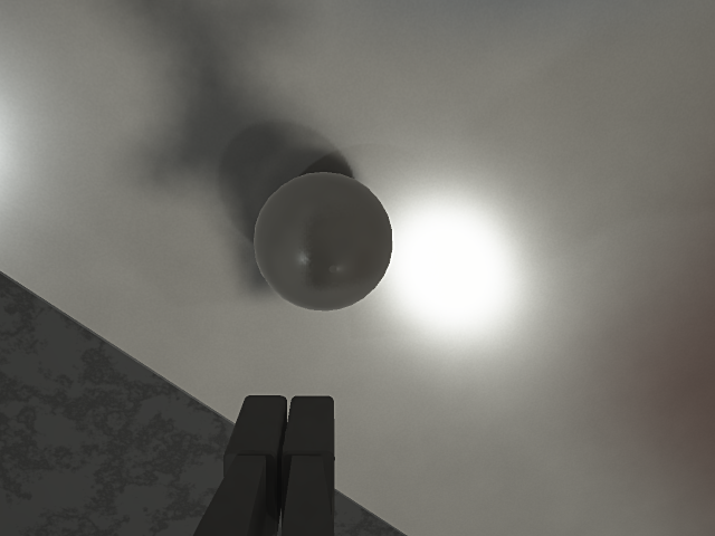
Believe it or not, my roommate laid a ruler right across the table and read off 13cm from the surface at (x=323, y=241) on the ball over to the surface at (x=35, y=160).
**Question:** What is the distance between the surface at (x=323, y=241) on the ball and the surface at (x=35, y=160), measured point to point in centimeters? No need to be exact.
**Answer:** 13cm

